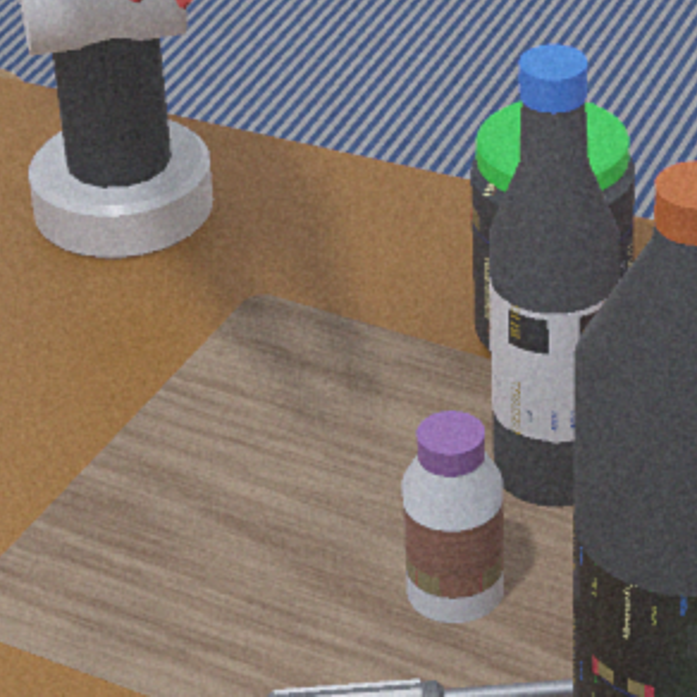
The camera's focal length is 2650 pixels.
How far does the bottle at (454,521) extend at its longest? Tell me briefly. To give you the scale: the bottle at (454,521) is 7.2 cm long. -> 7.2 cm end to end.
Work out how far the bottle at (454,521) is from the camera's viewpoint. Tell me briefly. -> The camera is 84.5 cm from the bottle at (454,521).
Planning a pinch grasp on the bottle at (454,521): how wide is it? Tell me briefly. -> 3.1 cm
